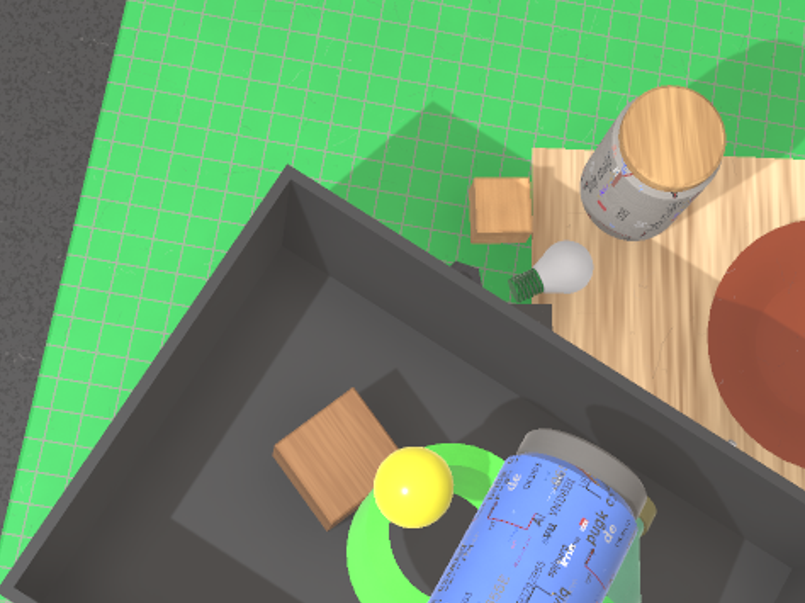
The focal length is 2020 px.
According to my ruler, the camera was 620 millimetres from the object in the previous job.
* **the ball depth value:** 1058 millimetres
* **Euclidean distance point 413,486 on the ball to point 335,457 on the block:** 104 millimetres
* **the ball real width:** 41 millimetres
